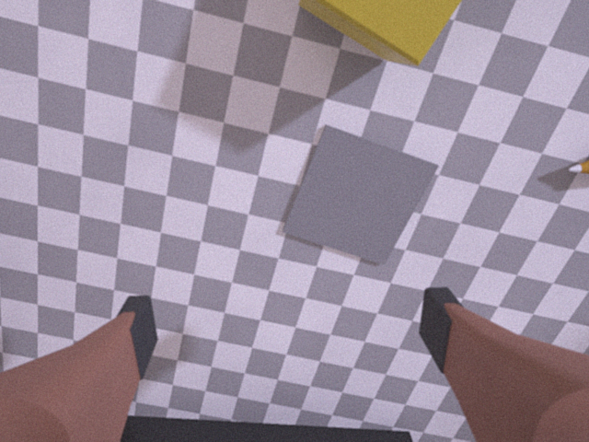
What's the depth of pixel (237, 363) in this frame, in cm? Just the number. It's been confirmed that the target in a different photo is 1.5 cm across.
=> 21.3
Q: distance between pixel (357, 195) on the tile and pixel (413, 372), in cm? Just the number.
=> 11.1
